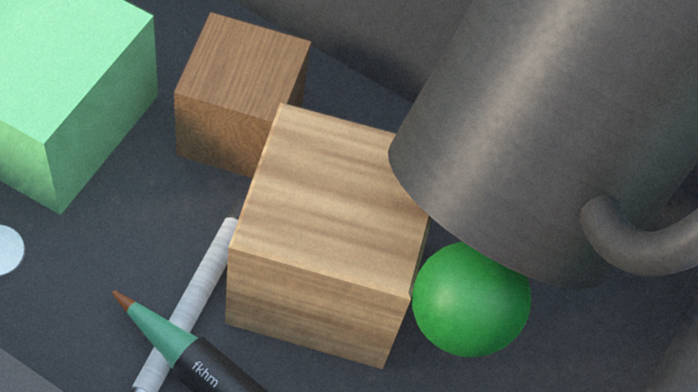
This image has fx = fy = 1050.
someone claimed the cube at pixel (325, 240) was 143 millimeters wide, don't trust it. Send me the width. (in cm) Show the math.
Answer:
Depth ≈ 28.9 cm
Opposite edges: (242, 209), (421, 260)
Size in pixels = √((421 - 242)² + (260 - 209)²) = 186 px
Physical size = depth × size in pixels / focal length = 28.9 × 186 / 1050 = 5.1 cm
